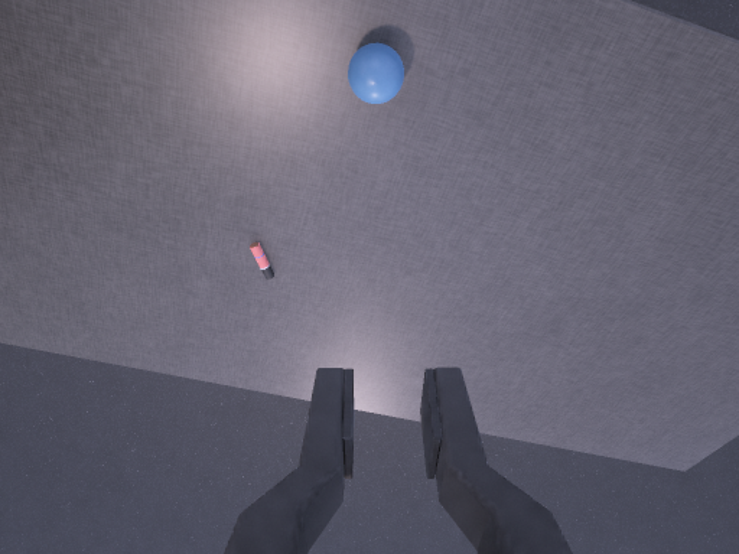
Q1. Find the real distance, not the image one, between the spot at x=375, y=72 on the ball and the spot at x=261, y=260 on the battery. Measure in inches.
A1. 9.2

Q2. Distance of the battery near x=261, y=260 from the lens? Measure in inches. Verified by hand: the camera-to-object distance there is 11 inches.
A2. 11

